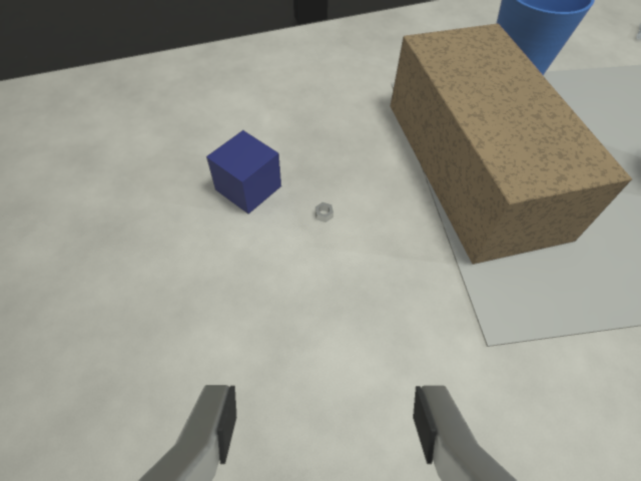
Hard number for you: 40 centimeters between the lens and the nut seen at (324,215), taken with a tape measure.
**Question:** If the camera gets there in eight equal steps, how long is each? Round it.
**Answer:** It works out to 5 centimeters.

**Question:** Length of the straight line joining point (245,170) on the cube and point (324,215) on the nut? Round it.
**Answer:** I get 8 centimeters.

